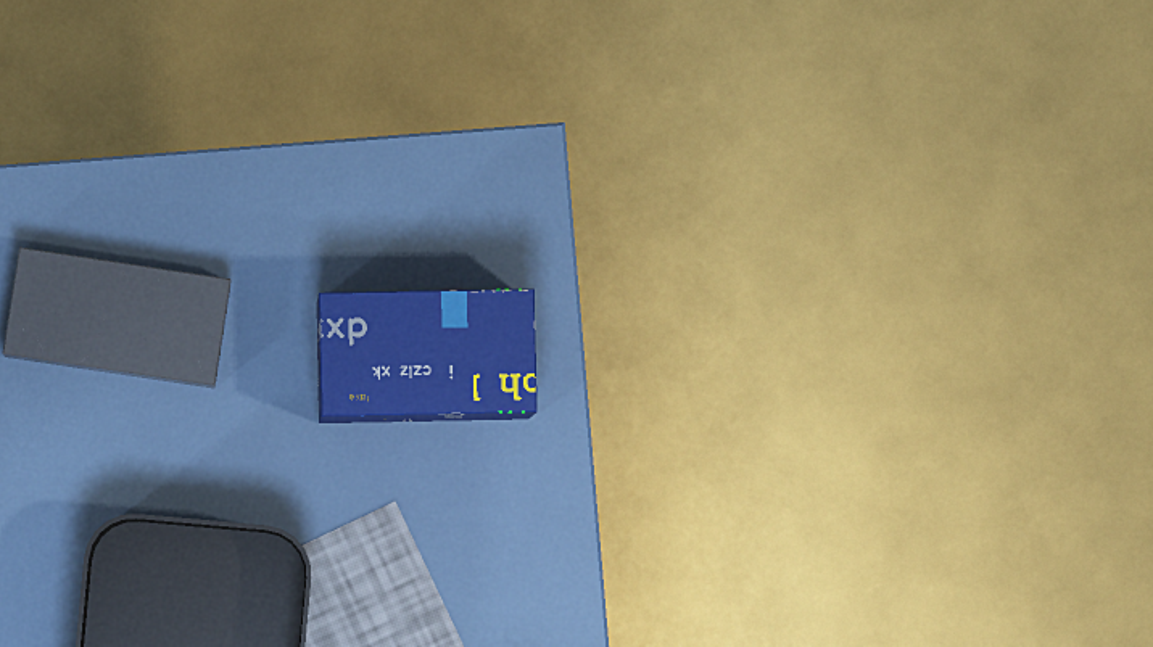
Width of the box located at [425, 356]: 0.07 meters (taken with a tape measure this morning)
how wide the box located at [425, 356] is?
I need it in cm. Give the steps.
Actual size: about 7.0 cm (your figure)
There's nothing to calculate: the width is 7.0 cm.
